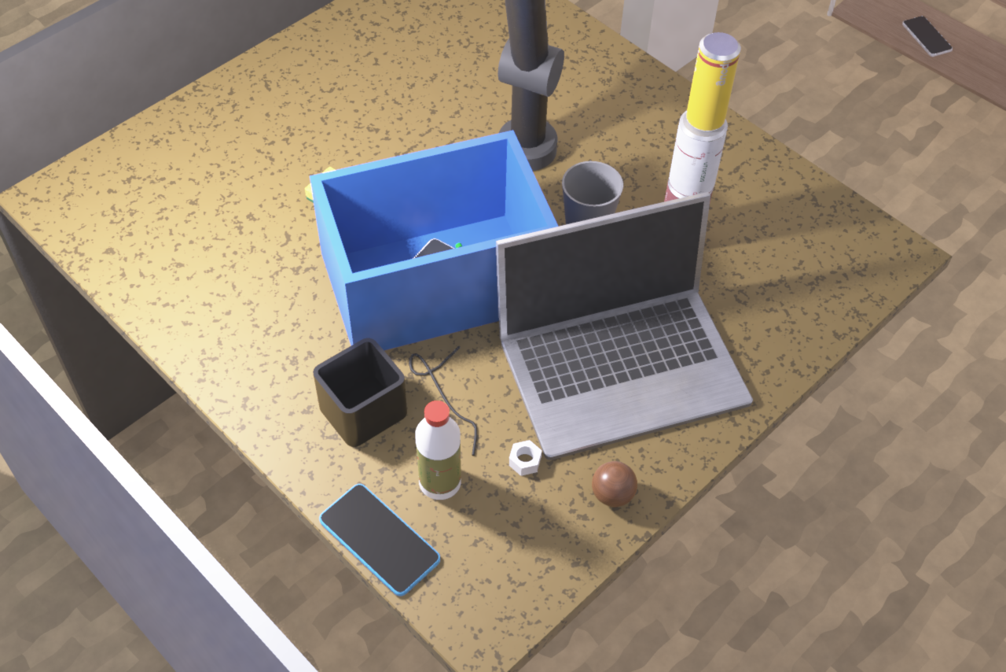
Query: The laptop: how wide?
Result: Roughly 0.3 m.
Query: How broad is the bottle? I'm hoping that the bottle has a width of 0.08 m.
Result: About 0.05 m across.
